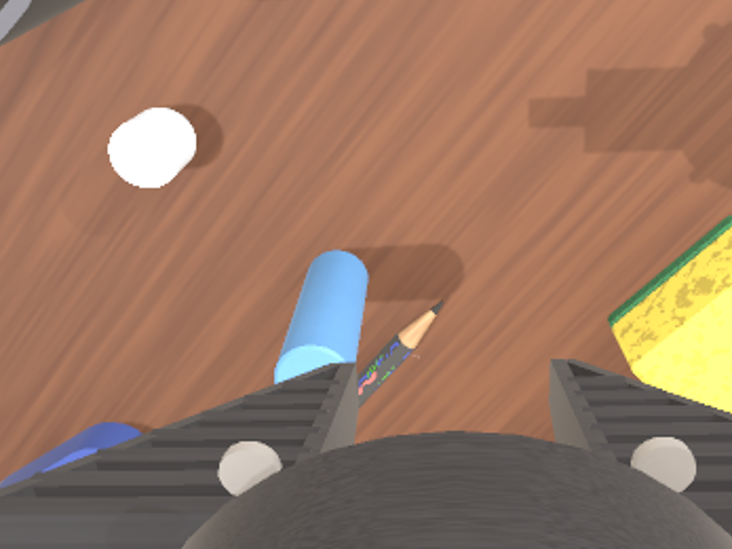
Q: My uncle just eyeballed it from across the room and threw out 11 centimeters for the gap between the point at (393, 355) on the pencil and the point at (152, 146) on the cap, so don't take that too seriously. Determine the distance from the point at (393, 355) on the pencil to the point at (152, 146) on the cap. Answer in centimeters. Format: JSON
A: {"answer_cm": 11.1}
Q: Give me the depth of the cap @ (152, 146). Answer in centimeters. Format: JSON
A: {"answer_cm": 22.5}
